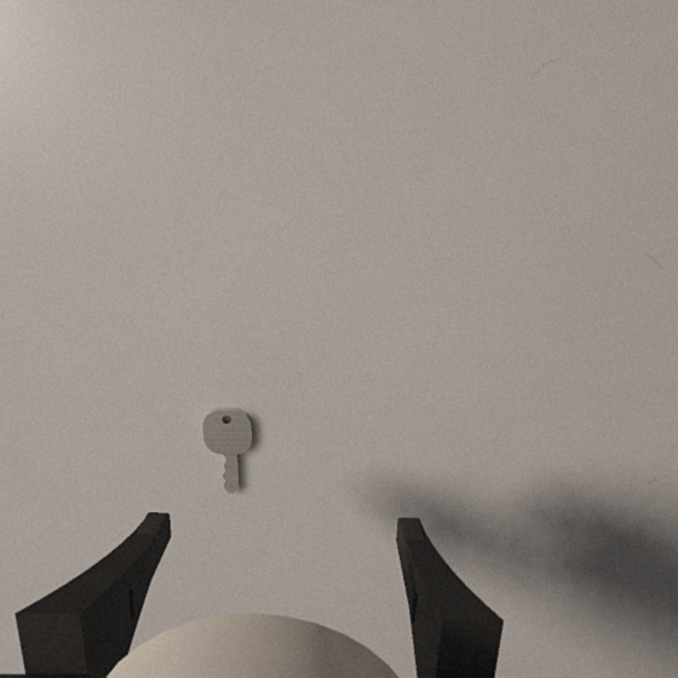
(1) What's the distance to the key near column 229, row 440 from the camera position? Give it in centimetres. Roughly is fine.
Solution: 22 centimetres.
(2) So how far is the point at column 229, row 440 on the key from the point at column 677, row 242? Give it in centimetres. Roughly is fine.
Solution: 20 centimetres.
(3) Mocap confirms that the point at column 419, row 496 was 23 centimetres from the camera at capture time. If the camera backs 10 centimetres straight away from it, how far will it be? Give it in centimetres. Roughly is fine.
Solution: 33 centimetres.
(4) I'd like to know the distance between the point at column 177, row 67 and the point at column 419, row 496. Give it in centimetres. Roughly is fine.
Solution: 20 centimetres.
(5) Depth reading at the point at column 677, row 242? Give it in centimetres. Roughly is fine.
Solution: 20 centimetres.
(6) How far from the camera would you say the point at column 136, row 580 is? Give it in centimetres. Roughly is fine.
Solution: 12 centimetres.
